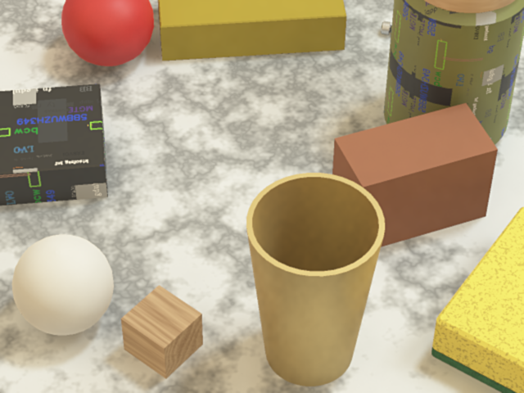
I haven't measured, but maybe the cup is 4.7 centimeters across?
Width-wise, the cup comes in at 6.5 centimeters.
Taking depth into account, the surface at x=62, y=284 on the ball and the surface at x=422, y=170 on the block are 21.6 centimeters apart.
